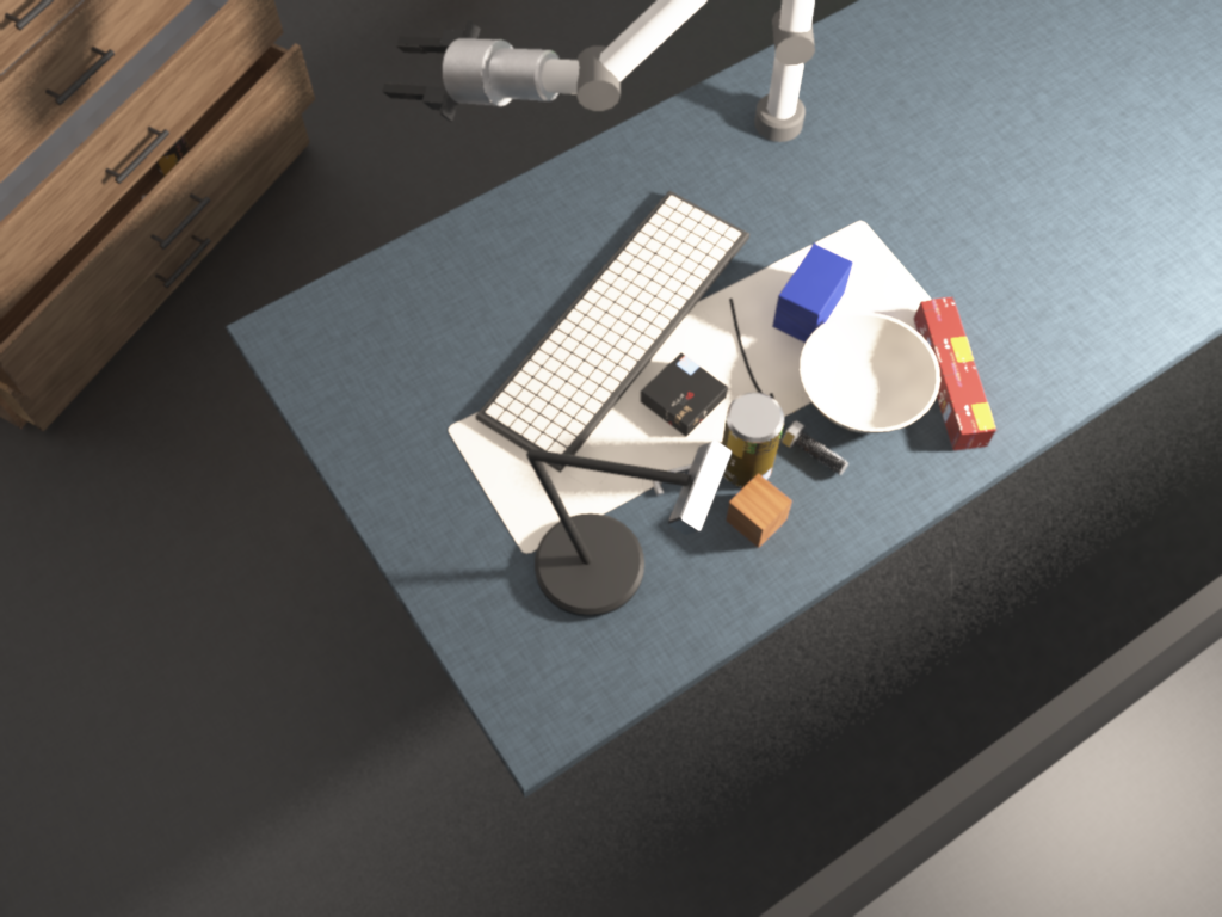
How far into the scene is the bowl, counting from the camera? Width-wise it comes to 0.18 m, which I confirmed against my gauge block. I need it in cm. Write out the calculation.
True size = 18.0 cm (as stated)
Edges: (801, 373), (938, 373)
Apparent size = 938 - 801 = 137 px
Focal length: about 1280 px
Distance from the camera = focal length * true size / apparent size = 1280 * 18.0 / 137 = 168.2 cm
